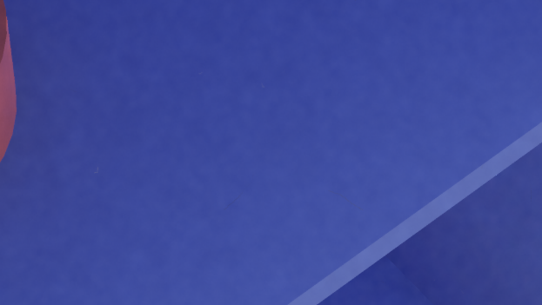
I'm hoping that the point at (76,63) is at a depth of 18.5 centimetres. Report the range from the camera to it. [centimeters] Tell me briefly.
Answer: Roughly 100.7 centimetres.
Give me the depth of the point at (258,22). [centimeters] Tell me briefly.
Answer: Roughly 101.7 centimetres.
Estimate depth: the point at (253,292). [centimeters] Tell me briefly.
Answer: 95.9 centimetres, roughly.
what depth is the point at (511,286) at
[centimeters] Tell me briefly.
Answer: The point at (511,286) sits about 123.3 centimetres away.
